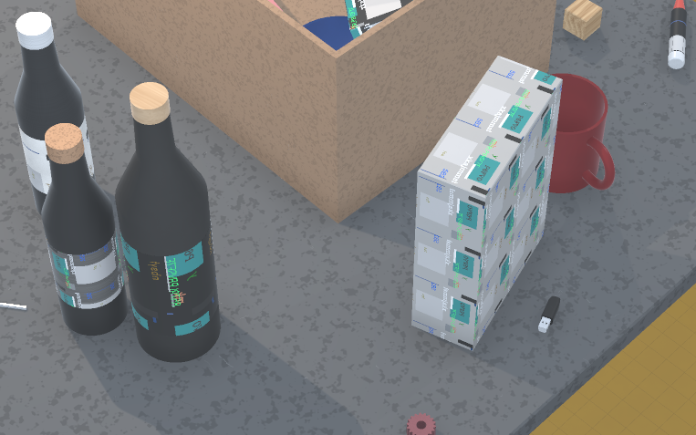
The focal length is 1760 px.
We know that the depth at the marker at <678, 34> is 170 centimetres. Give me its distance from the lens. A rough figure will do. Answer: 170 centimetres from the camera.
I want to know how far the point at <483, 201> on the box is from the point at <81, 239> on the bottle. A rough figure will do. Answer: Straight line: 32 centimetres.
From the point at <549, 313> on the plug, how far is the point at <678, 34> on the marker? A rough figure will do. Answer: 37 centimetres
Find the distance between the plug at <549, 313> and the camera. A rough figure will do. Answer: It's 148 centimetres away.
